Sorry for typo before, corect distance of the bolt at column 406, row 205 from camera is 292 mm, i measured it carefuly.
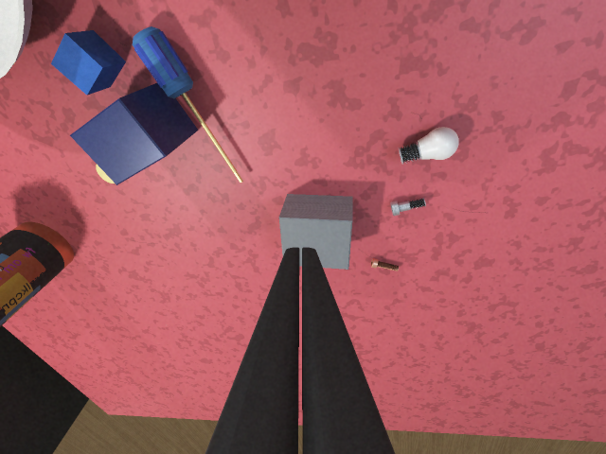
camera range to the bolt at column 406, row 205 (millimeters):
292
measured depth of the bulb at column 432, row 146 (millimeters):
244
